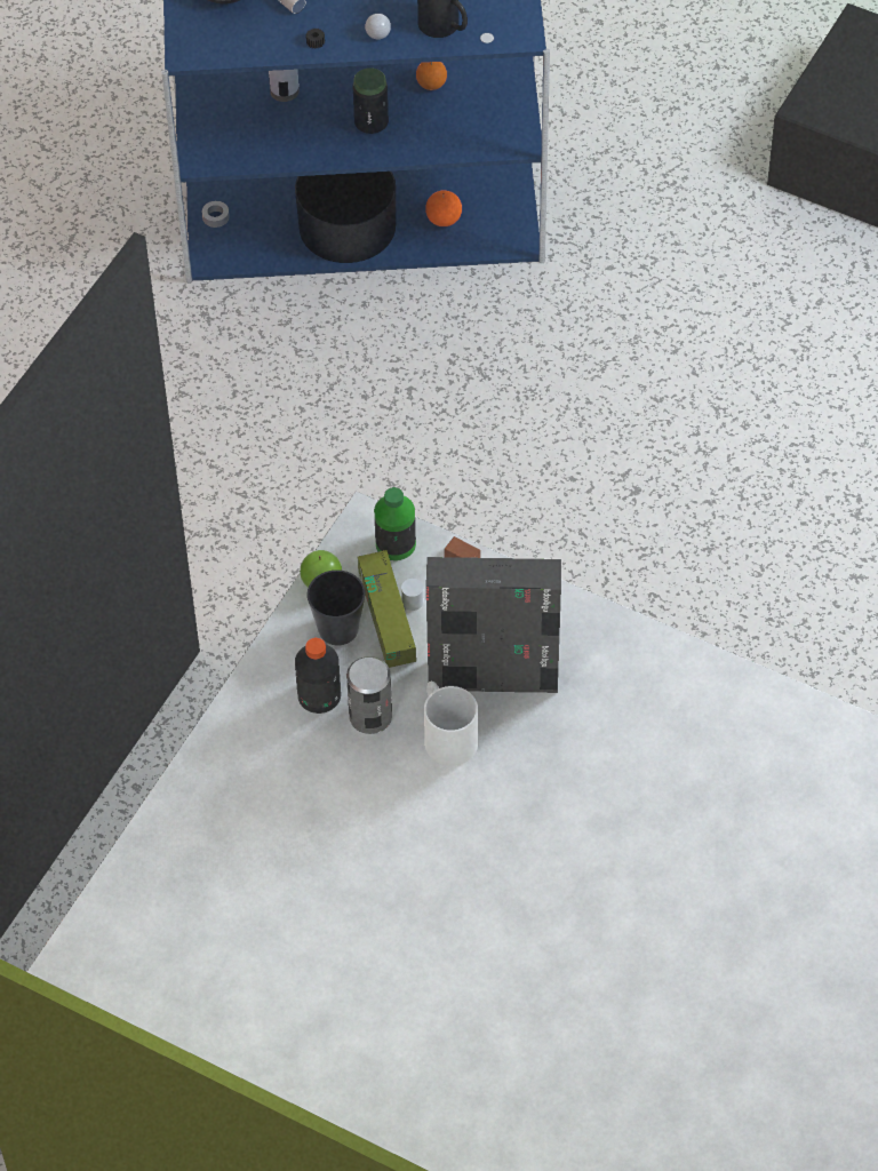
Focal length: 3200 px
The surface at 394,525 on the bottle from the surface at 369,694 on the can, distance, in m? 0.33
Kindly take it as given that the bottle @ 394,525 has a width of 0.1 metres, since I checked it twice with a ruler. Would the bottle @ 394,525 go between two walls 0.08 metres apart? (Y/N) N
